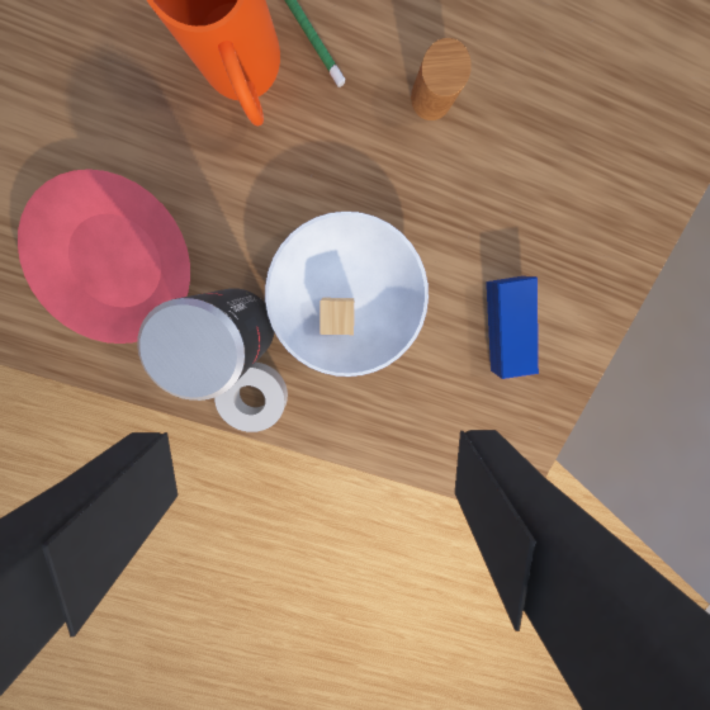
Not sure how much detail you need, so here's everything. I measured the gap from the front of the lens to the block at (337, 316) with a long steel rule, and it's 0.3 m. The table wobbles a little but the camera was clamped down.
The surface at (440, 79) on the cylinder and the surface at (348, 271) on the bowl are 0.16 m apart.
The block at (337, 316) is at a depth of 0.3 m.
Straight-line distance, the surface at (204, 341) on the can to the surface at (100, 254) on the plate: 0.18 m.
